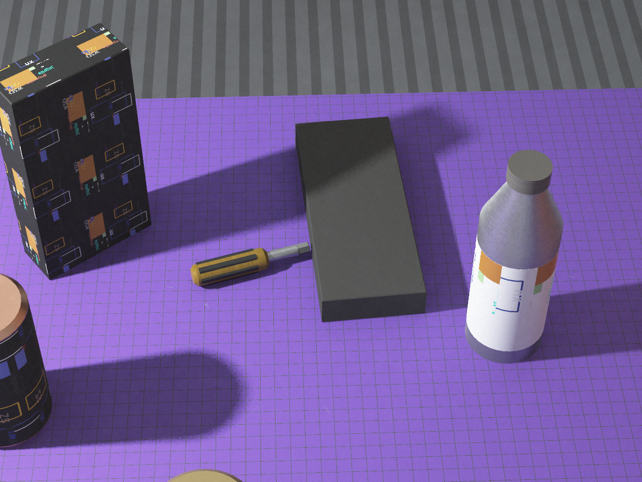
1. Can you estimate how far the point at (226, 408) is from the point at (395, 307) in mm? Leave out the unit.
154
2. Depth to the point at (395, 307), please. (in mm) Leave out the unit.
1052
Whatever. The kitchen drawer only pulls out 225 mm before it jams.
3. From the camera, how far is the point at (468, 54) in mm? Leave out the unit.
2650
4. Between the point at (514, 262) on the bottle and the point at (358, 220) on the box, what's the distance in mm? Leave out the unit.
182
